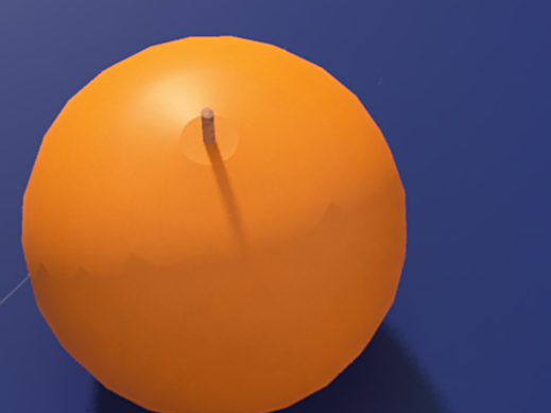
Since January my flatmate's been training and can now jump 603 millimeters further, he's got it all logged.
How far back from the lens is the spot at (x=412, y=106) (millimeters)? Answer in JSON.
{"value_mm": 619}
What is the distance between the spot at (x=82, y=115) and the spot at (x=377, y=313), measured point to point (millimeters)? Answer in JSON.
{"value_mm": 72}
